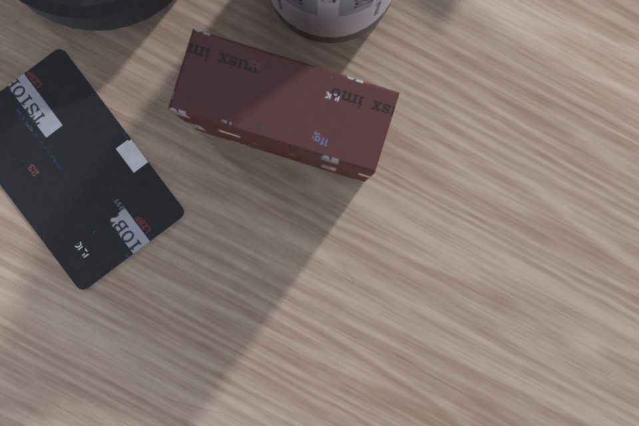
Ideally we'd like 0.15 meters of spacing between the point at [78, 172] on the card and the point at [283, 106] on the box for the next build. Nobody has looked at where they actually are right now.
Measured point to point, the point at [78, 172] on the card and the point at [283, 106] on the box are 0.12 meters apart.
